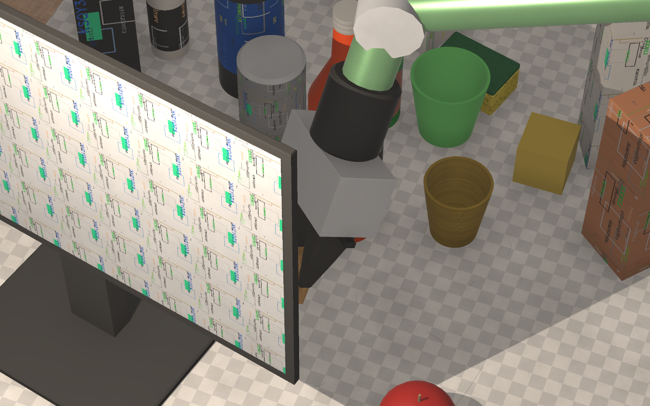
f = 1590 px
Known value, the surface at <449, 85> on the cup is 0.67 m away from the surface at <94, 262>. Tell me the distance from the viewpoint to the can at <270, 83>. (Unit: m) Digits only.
2.25
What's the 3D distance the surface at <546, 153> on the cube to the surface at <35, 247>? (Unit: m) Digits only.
0.74
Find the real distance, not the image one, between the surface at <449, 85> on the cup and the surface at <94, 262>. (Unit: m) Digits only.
0.67
